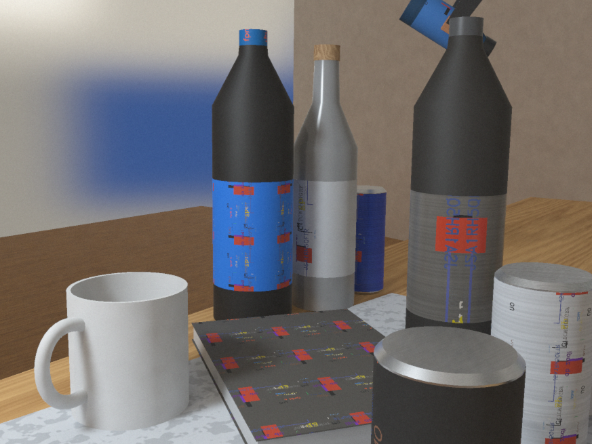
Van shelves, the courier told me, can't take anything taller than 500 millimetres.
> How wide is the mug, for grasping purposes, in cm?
The span of the mug from edge to edge is 10.7 cm.
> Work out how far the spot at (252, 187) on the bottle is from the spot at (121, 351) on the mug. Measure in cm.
Straight-line distance, the spot at (252, 187) on the bottle to the spot at (121, 351) on the mug: 25.7 cm.
